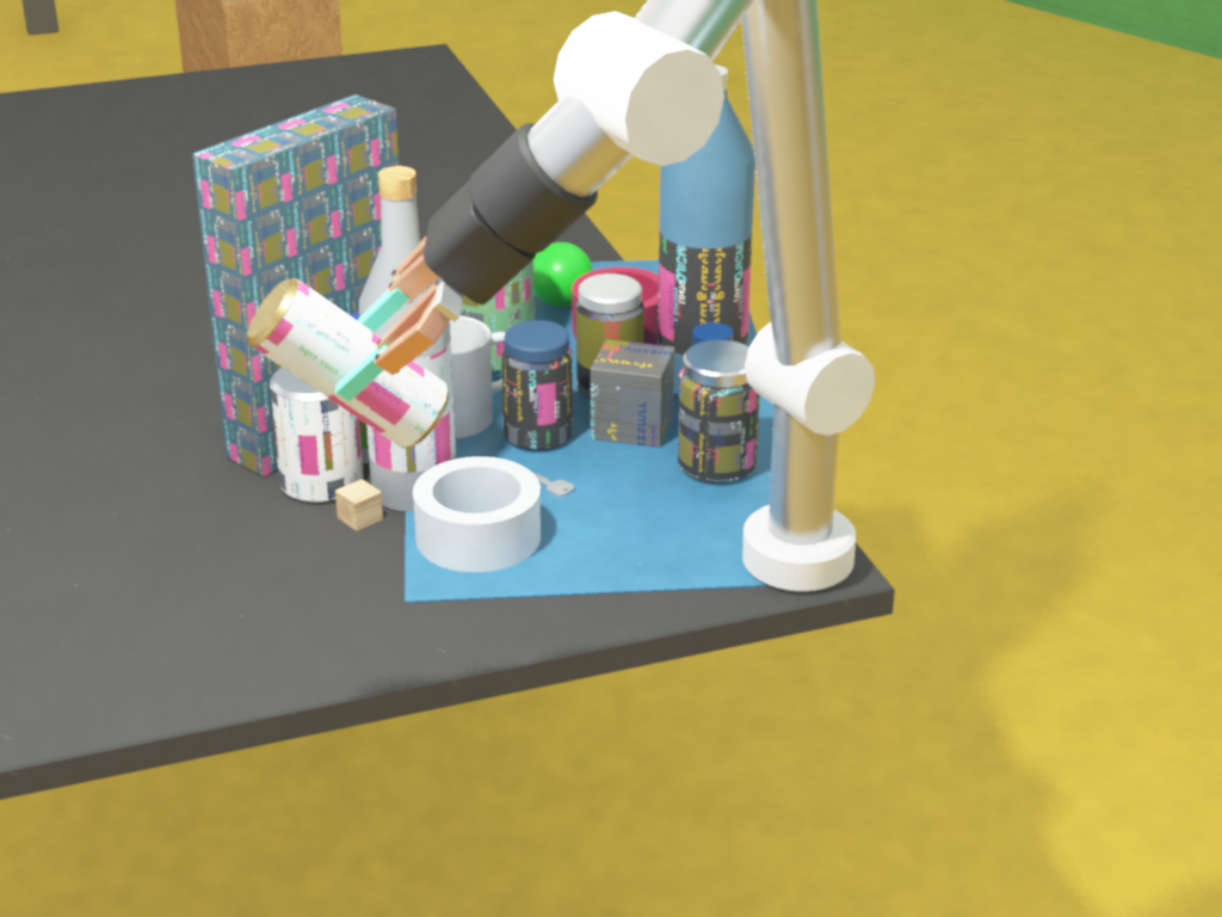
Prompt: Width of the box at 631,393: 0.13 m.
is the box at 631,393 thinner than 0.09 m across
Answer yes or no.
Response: No.

